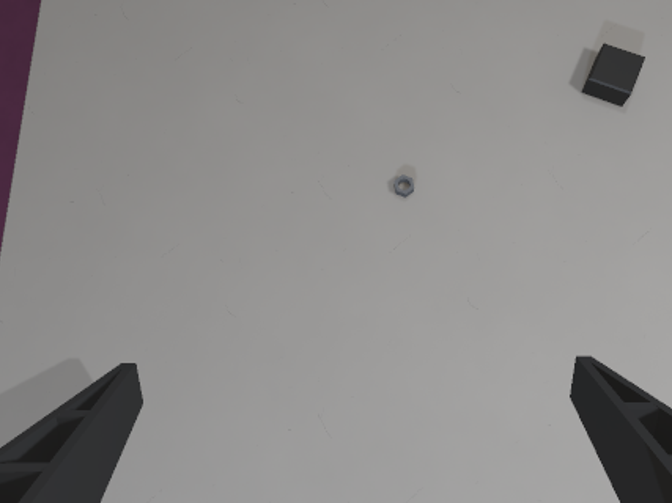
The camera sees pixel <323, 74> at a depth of 0.445 m.
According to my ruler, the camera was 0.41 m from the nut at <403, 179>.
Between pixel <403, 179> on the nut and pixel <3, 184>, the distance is 1.301 m.
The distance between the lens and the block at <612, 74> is 0.405 m.
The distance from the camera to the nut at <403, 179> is 0.41 m.
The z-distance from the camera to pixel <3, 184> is 1.407 m.
